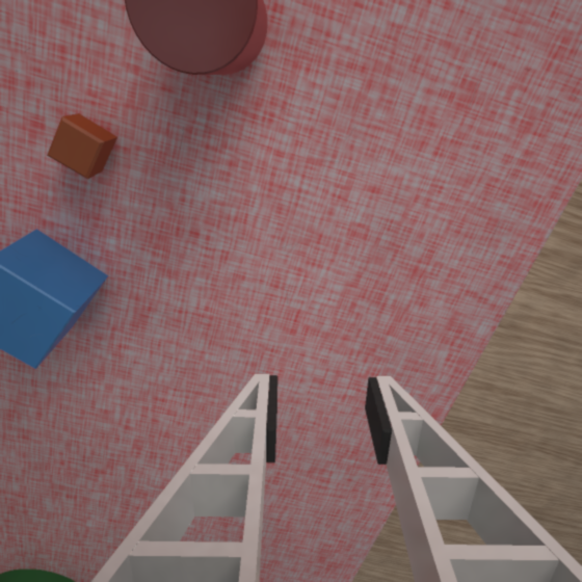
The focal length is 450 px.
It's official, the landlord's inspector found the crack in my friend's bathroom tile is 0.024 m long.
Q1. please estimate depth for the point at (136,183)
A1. 0.216 m

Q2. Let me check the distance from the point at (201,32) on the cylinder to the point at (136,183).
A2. 0.098 m

